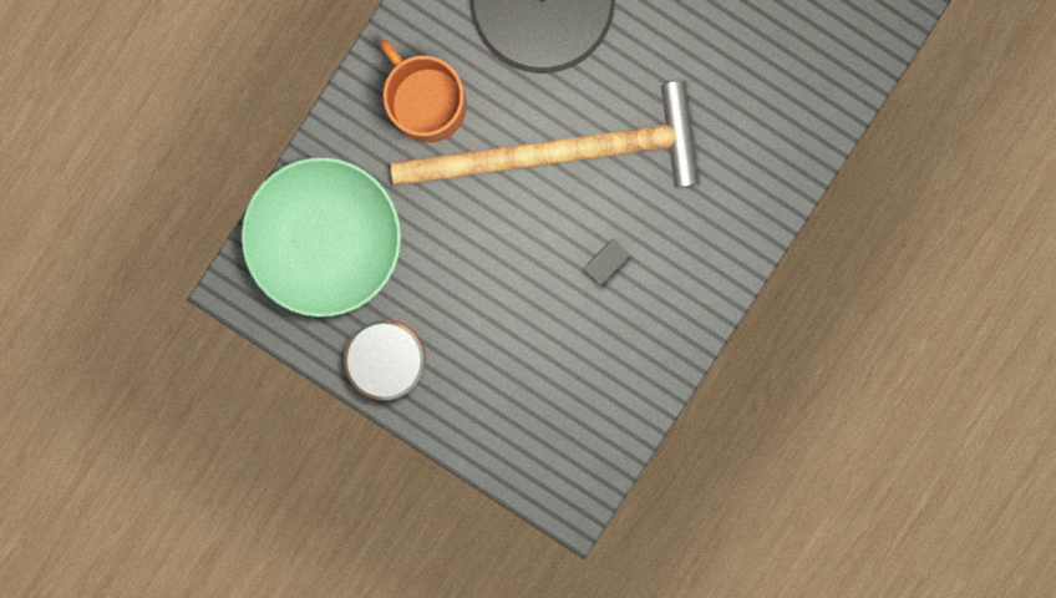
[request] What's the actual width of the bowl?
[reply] Maybe 0.16 metres.
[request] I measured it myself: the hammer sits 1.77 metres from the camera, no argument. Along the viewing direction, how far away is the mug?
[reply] That's 1.79 metres.
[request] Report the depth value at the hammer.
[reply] Based on your figure, 1.77 metres.
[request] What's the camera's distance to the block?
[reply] That's 1.76 metres.
